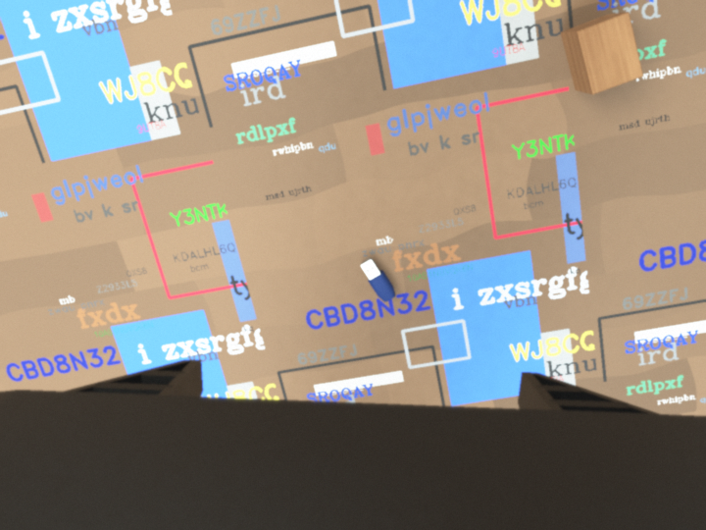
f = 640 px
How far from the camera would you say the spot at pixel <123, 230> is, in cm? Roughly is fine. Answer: 43cm
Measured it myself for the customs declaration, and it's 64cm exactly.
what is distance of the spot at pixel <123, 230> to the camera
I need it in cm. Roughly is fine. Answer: 64cm
